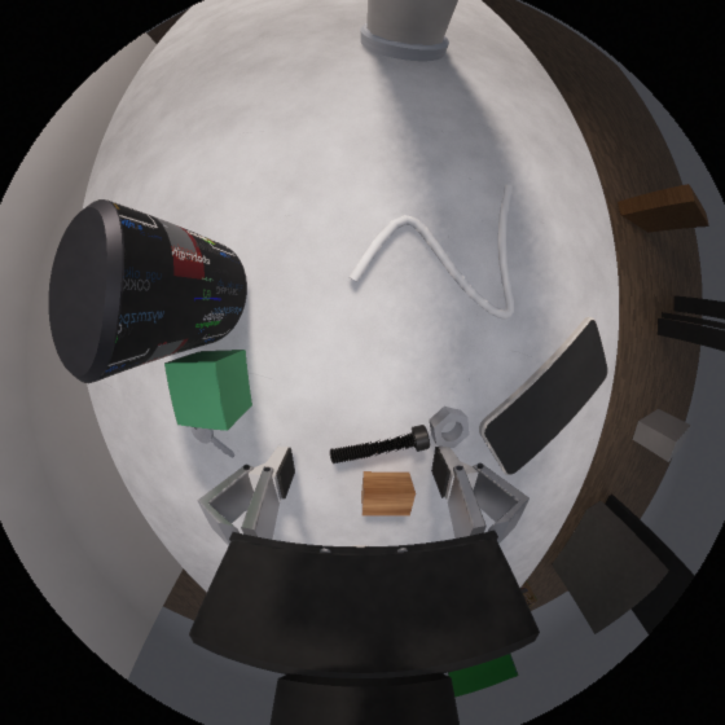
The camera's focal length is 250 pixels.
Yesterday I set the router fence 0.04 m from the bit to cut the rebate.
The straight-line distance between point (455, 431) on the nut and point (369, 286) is 0.12 m.
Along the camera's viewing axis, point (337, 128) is 0.12 m out.
